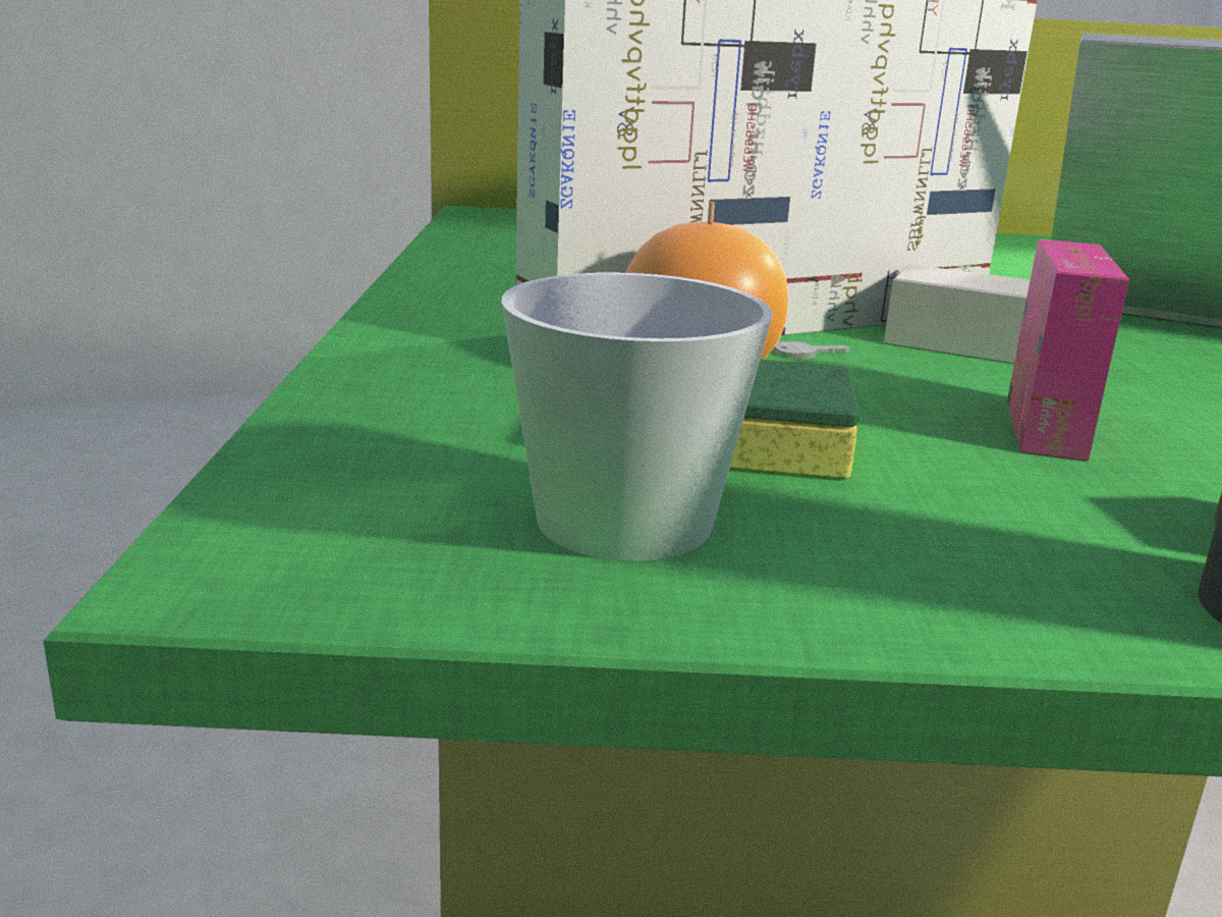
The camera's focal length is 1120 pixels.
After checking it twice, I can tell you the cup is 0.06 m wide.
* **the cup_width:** 0.06 m
